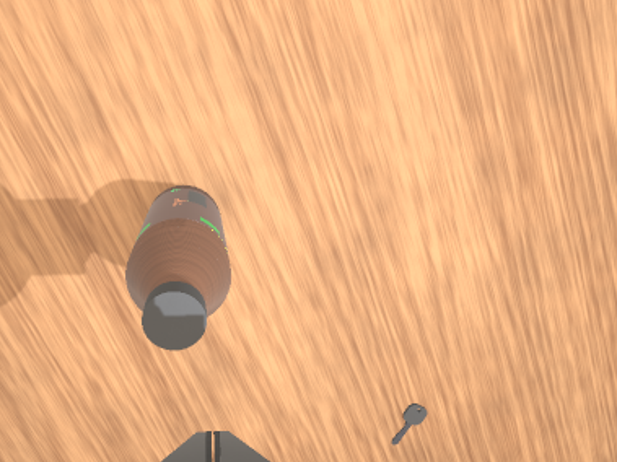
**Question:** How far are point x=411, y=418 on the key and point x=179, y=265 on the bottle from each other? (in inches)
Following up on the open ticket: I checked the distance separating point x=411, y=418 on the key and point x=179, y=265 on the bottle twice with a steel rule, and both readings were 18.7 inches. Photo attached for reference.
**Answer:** 18.7

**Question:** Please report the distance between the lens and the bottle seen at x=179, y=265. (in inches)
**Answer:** 12.9

